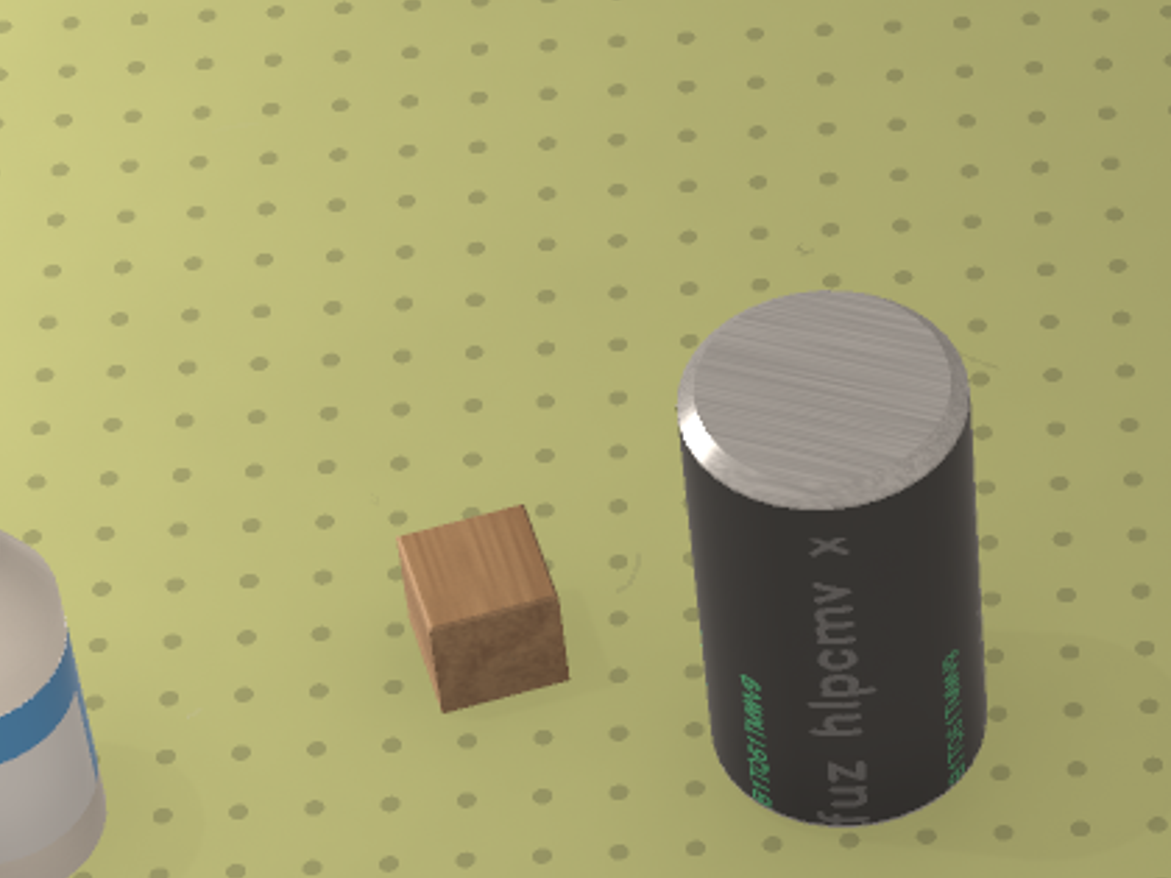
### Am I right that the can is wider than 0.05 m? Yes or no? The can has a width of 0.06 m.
Yes

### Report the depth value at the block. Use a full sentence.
The camera is separated from the block by 1.39 m.

